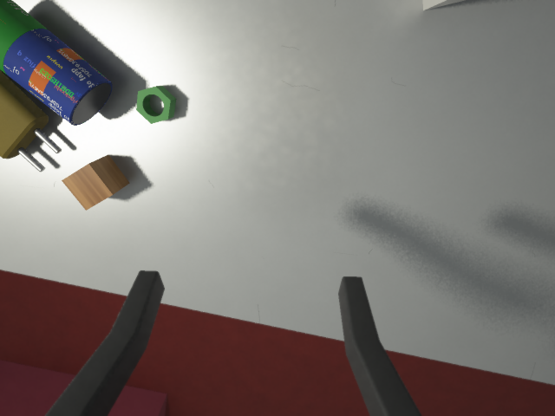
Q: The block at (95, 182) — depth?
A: Approx. 20.6 centimetres
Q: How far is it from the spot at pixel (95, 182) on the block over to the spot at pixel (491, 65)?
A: Approx. 23.8 centimetres
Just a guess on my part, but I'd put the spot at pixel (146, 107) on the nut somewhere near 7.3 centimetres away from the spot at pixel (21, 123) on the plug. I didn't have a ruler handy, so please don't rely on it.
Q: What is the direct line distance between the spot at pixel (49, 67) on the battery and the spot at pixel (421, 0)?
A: Approx. 19.6 centimetres
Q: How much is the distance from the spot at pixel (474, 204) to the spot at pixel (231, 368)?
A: Approx. 134.9 centimetres
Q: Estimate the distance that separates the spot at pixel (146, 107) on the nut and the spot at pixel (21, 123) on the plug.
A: Approx. 7.4 centimetres
